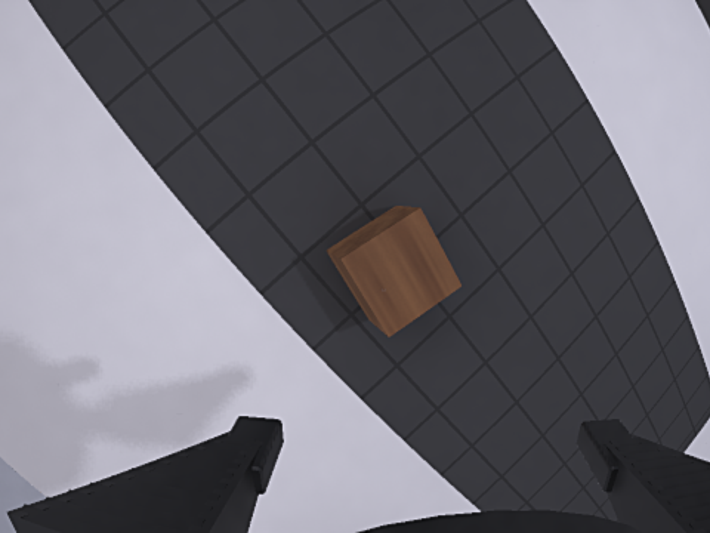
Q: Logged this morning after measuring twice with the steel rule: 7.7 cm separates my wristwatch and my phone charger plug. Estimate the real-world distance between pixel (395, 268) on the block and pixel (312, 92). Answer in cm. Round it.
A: 8 cm.
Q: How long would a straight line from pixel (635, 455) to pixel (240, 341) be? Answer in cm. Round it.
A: 17 cm.
